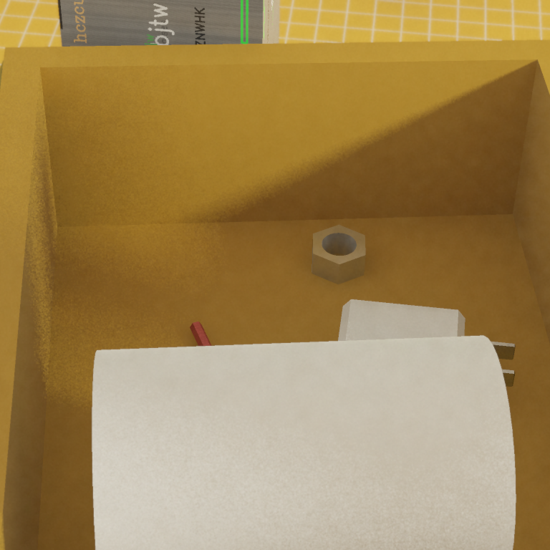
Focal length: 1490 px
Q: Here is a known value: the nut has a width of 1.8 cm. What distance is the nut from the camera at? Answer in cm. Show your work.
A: Real span = 1.8 cm (given)
Endpoints: (312, 254), (365, 254)
Apparent span = 365 - 312 = 53 px
Distance = focal length * real span / apparent span = 1490 * 1.8 / 53 = 50.6 cm
